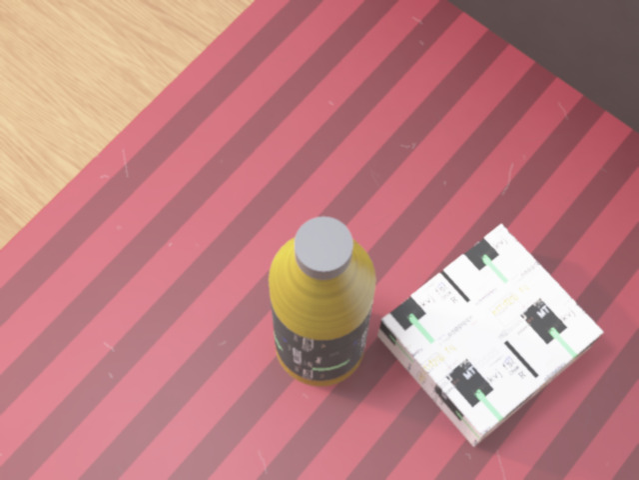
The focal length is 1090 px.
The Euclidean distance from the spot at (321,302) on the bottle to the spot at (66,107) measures 1.222 m.
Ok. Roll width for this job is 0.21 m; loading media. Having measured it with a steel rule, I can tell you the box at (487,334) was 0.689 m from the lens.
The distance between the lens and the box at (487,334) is 0.689 m.
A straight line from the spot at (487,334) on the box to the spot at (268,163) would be 0.201 m long.
